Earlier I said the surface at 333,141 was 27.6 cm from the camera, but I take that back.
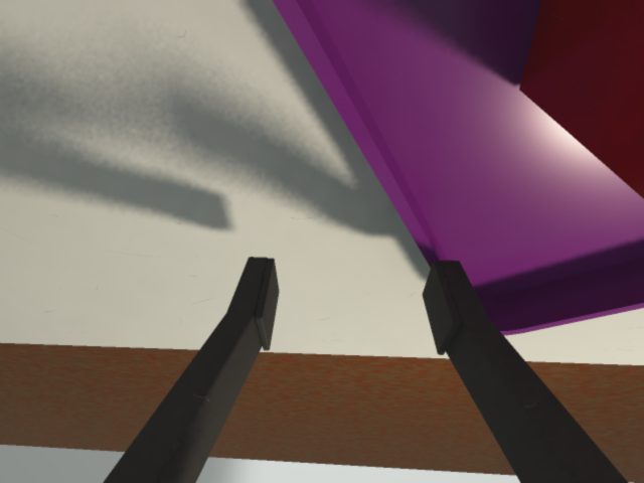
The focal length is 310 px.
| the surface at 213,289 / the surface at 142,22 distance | 12.9 cm |
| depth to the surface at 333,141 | 11.3 cm |
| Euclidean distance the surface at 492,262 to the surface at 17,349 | 274.8 cm |
